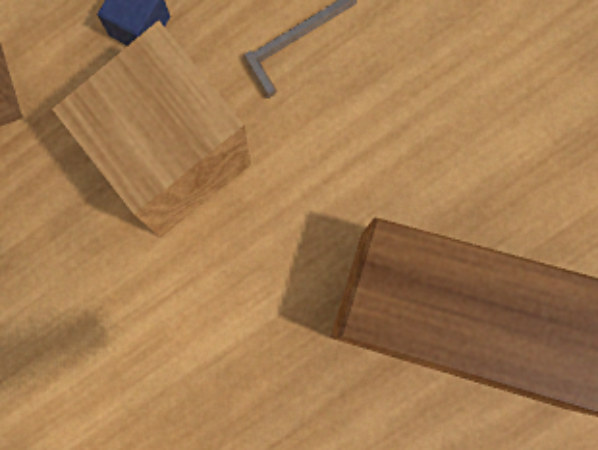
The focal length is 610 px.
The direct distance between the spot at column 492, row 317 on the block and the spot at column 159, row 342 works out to 4.9 inches.
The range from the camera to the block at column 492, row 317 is 8.4 inches.
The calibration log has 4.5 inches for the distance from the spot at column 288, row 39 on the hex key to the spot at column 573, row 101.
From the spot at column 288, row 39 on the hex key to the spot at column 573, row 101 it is 4.5 inches.
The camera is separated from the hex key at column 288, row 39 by 10.4 inches.
